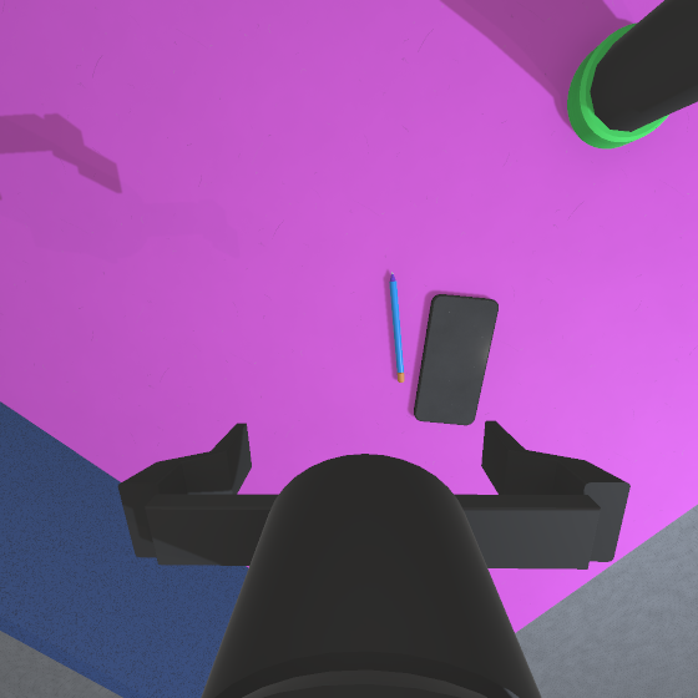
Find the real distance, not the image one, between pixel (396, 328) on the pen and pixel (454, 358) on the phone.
Around 7.4 centimetres
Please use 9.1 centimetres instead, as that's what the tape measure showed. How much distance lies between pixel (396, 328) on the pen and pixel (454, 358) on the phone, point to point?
9.1 centimetres
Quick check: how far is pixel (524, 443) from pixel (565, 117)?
Around 43 centimetres
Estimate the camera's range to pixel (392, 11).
Around 35 centimetres
